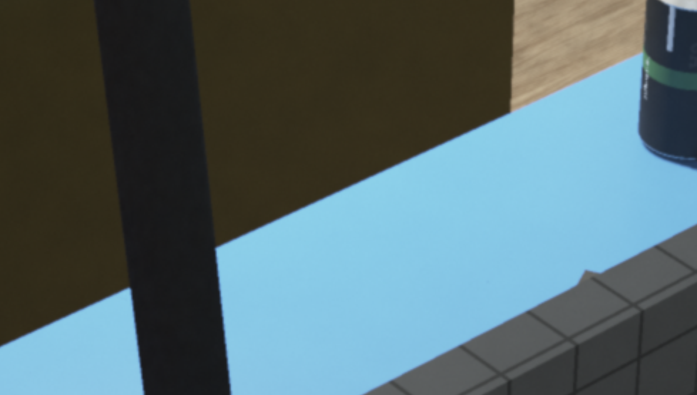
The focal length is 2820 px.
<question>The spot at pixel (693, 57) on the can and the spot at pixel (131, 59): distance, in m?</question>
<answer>0.64</answer>
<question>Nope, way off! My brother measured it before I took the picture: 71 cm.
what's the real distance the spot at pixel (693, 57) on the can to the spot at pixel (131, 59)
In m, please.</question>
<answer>0.71</answer>
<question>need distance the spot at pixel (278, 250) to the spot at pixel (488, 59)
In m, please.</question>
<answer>0.64</answer>
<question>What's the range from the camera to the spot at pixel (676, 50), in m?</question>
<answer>2.02</answer>
